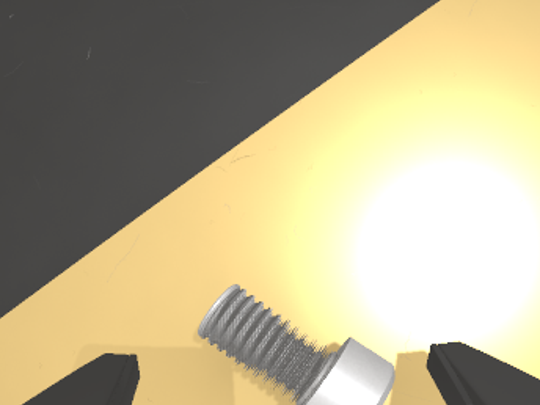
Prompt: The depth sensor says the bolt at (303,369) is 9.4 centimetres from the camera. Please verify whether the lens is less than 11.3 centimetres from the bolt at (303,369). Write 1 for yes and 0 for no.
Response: 1

